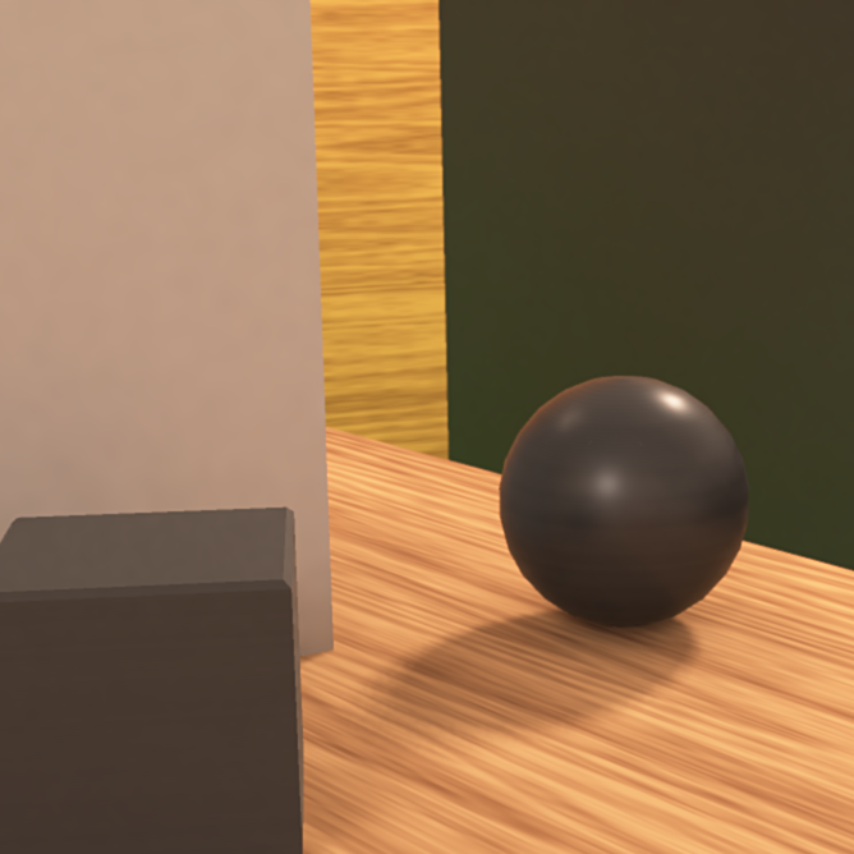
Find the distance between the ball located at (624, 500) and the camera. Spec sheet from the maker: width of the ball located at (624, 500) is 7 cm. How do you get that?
Physical span = 7.0 cm (from the question)
Endpoints: (499, 501), (748, 501)
Apparent span = 748 - 499 = 249 px
Focal length ≈ 1950 px
Distance from the camera = focal length * physical span / apparent span = 1950 * 7.0 / 249 = 54.8 cm
